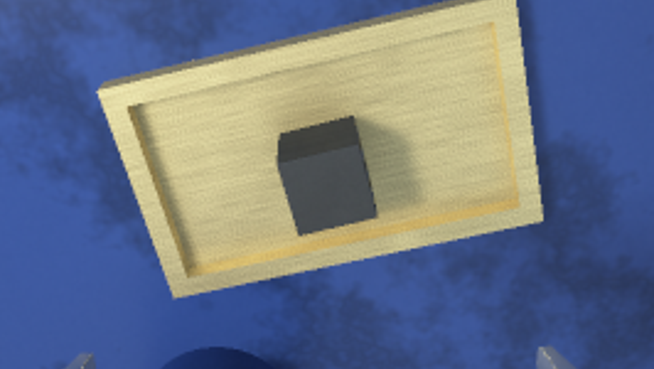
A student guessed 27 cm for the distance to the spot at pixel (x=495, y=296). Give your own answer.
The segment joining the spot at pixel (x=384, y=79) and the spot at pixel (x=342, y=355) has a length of 12 cm.
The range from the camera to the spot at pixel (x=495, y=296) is 31 cm.
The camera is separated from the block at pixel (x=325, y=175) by 25 cm.
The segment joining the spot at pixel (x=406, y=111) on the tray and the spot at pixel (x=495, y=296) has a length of 9 cm.
